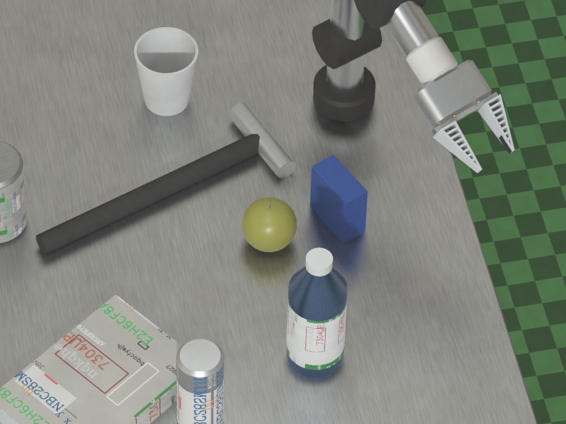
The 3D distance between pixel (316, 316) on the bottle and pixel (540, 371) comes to 1.09 m.
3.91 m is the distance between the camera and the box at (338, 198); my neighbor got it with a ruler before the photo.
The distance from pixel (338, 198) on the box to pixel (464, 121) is 1.18 m.
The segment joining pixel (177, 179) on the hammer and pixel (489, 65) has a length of 1.25 m.
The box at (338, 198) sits 3.91 m from the camera.
